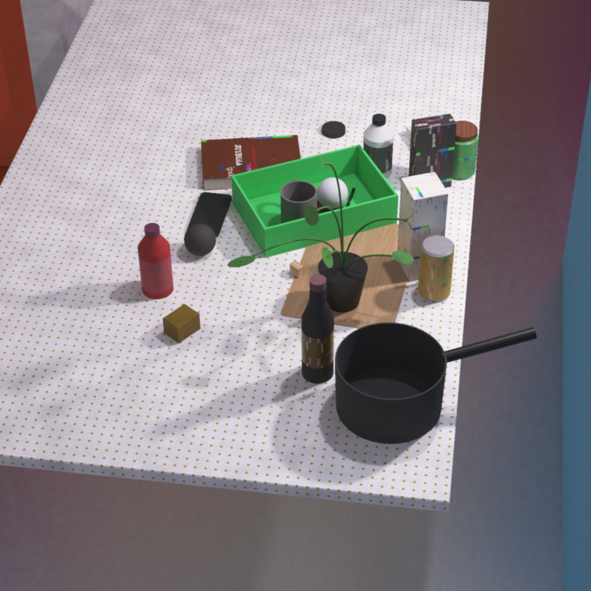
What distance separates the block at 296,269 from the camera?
282cm
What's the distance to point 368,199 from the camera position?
303cm
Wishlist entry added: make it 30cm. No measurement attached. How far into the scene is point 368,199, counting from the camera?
303cm
